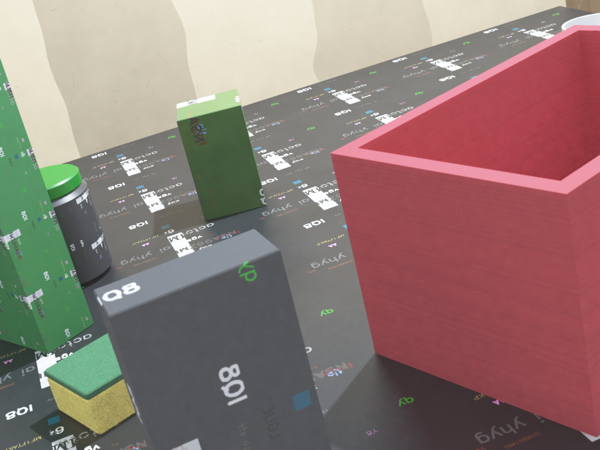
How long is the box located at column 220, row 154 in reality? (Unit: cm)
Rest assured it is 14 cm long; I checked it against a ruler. 14
